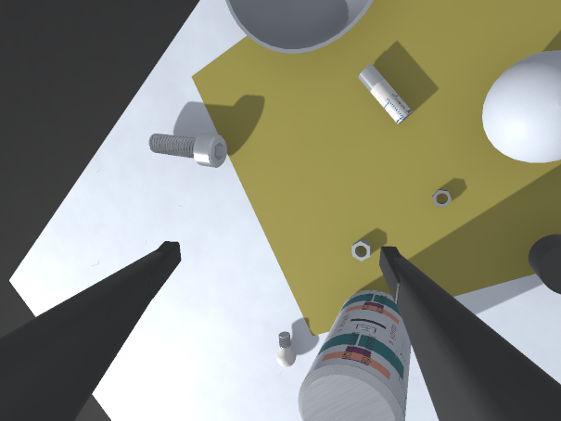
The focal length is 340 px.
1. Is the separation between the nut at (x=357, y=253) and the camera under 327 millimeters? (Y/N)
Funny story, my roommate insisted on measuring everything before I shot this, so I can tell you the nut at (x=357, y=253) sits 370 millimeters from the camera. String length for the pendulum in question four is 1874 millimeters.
N
